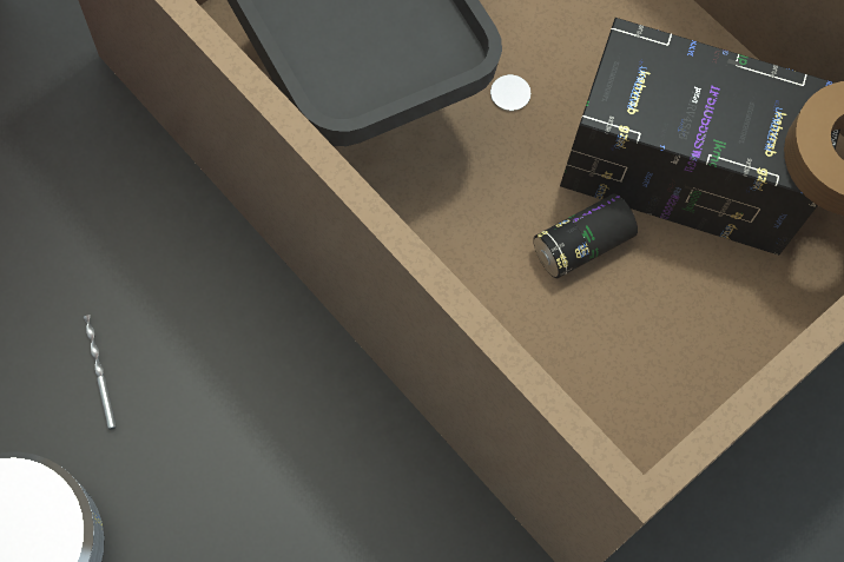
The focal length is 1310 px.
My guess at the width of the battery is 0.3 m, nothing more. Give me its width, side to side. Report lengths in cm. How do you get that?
Distance from the camera ≈ 69.4 cm
Endpoints: (574, 214), (596, 255)
Span in the image = √((596 - 574)² + (255 - 214)²) = 47 px
True span = distance from the camera · span in the image / focal length = 69.4 · 47 / 1310 = 2.5 cm
